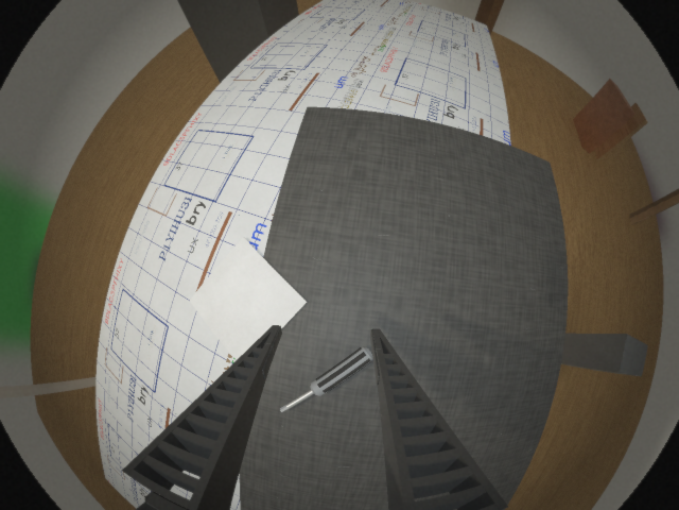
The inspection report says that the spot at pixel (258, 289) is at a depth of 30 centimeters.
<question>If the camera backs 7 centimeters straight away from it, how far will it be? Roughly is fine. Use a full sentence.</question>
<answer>Going by the figure you gave, it's 37 centimeters.</answer>
